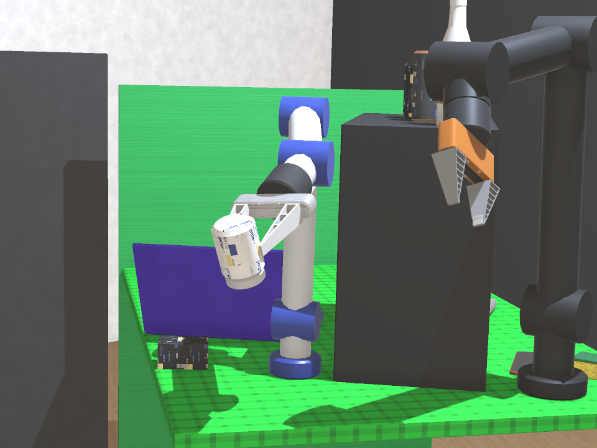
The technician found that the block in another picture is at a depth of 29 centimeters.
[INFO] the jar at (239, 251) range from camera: 150 centimeters.
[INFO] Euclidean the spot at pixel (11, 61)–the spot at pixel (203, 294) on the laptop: 121 centimeters.
